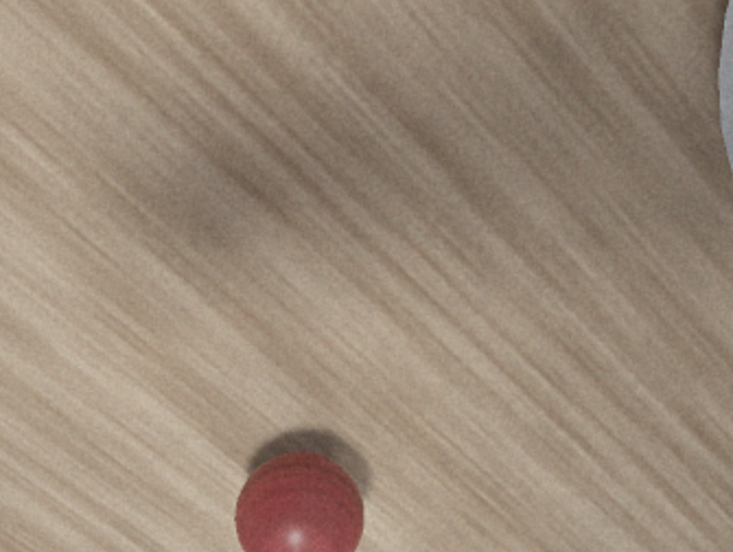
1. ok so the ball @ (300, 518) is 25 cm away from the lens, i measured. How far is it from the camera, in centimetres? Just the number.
25
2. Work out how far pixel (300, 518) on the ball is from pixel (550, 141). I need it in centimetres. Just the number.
13.4
